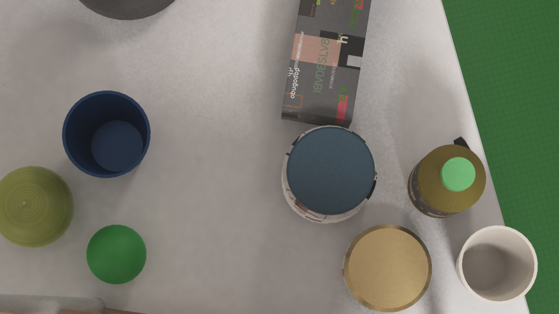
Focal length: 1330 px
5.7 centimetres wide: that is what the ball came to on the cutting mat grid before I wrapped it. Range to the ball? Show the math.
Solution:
Actual size ≈ 5.7 cm (given)
Edge pixels: (86, 254), (146, 254)
Apparent size = 146 - 86 = 60 px
Distance = focal length × actual size / apparent size = 1330 × 5.7 / 60 = 126.3 cm
